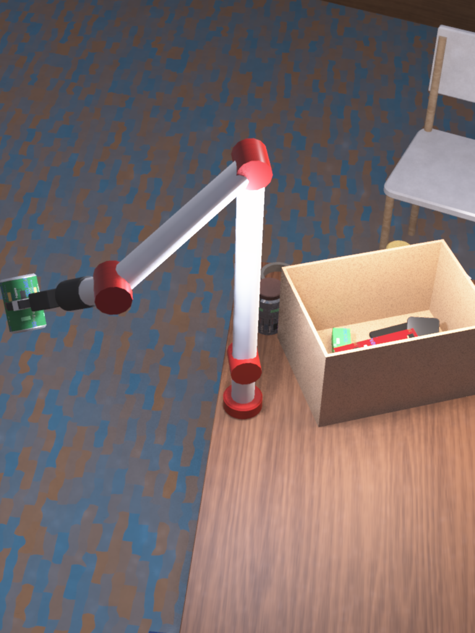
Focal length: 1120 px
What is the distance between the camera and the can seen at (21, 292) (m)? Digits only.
2.22
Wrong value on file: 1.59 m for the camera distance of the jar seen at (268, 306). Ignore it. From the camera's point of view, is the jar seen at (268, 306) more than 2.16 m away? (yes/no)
yes
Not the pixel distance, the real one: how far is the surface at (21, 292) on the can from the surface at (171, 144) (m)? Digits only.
2.5
